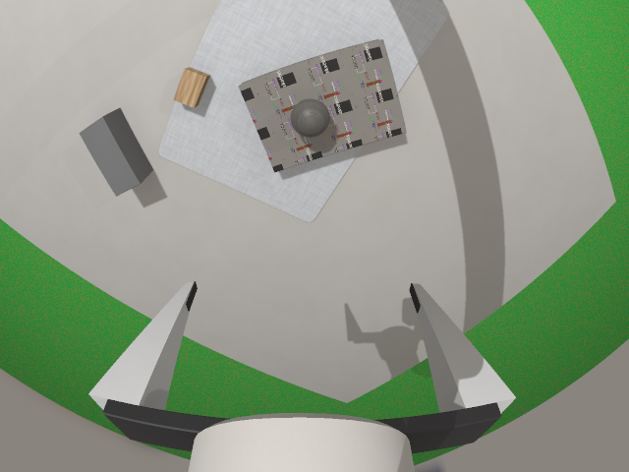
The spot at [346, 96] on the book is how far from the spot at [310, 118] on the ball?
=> 64 millimetres.
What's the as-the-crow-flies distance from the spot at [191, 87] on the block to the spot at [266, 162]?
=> 143 millimetres.
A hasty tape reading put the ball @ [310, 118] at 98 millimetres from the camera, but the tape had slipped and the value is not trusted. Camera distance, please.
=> 326 millimetres.
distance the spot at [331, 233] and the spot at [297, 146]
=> 159 millimetres.
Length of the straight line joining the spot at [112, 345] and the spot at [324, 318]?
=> 2061 millimetres.
